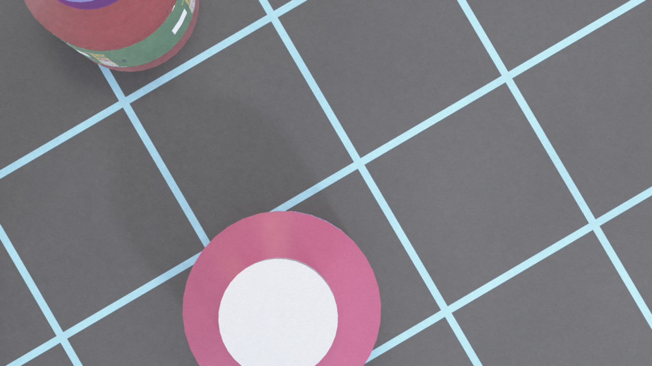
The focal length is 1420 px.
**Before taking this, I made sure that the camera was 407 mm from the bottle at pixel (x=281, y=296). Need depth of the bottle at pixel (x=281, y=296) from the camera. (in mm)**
407

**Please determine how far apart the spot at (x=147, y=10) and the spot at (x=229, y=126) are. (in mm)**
92

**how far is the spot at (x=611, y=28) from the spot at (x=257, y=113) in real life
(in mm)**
137

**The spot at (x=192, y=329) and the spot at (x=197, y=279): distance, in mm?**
16

